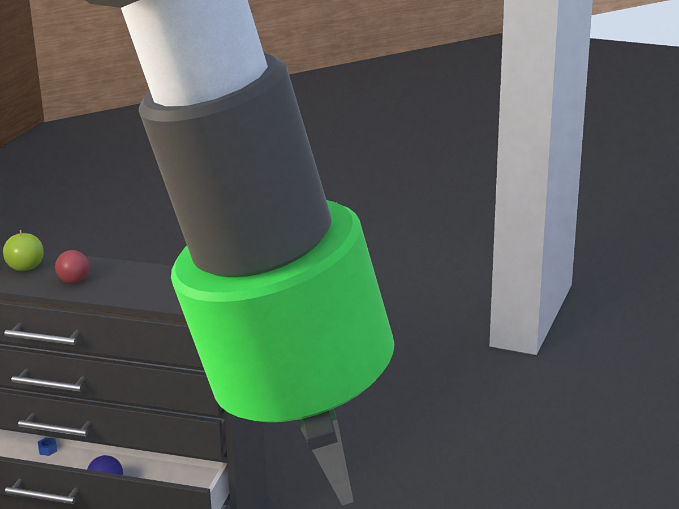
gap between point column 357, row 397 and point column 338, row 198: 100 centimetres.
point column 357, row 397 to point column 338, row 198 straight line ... 100 centimetres
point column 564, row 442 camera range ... 246 centimetres
